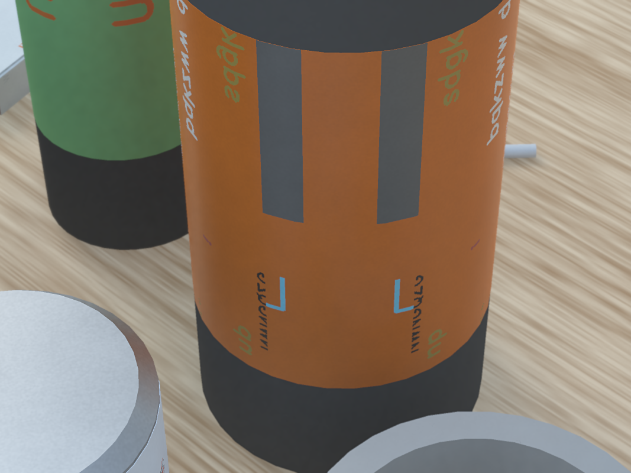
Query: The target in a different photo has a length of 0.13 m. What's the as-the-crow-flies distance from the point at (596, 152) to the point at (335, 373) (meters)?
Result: 0.181 m
